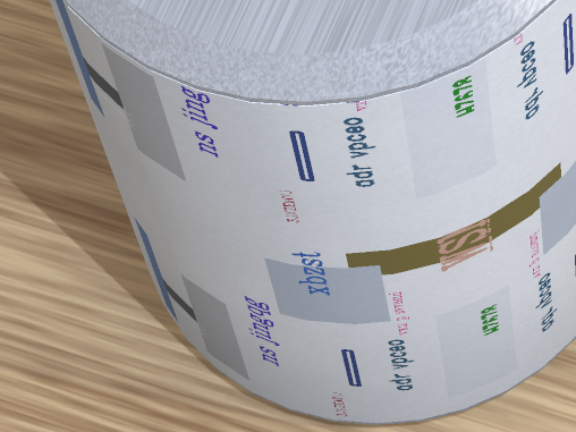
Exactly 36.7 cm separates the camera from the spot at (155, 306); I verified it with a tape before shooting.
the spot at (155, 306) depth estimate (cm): 36.7
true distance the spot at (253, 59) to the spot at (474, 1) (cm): 2.2
